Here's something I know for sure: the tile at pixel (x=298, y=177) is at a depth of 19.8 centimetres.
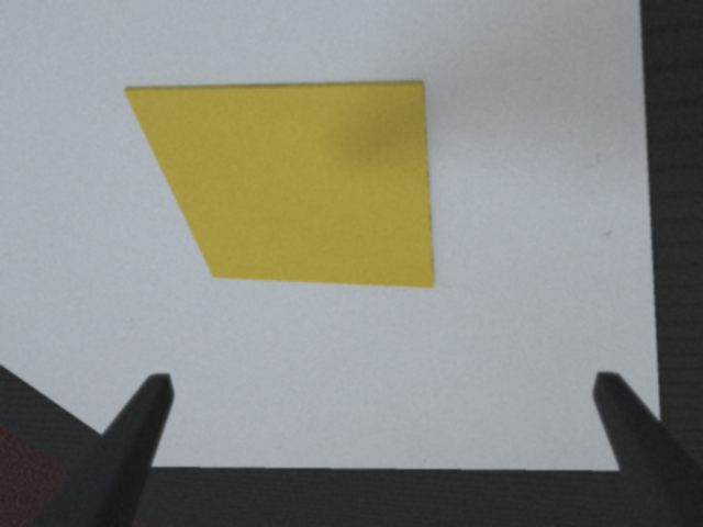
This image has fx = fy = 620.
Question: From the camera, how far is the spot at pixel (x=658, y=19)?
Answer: Roughly 14.4 centimetres.

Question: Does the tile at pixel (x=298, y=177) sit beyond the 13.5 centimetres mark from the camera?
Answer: Yes.

